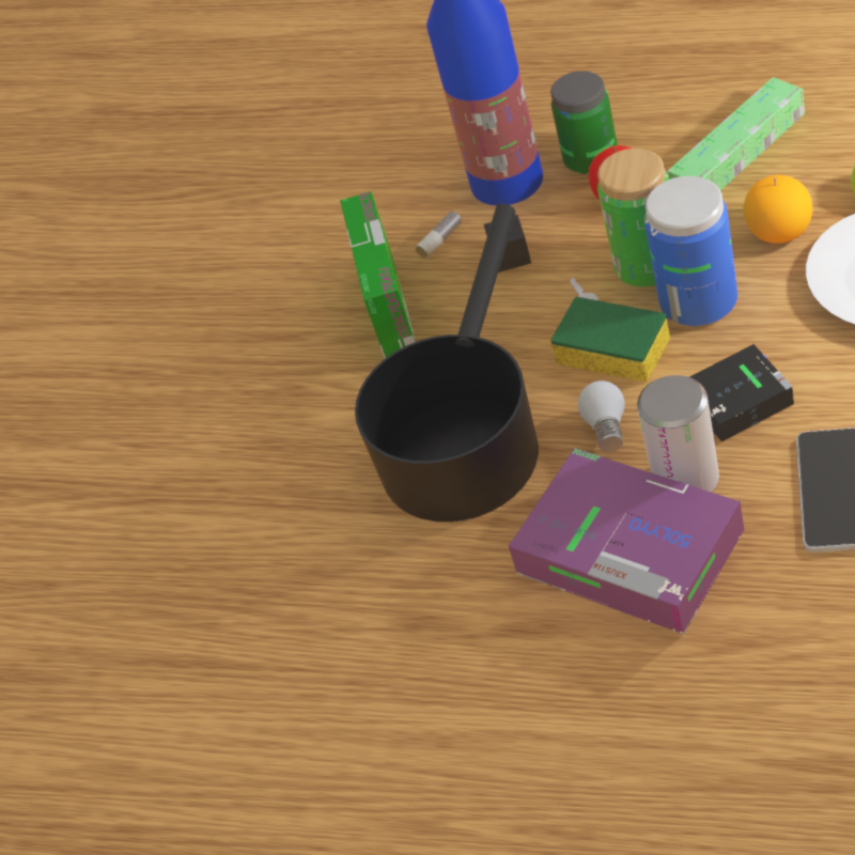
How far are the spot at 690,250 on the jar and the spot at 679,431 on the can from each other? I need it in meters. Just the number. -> 0.24
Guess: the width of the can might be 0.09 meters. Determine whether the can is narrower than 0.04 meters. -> no
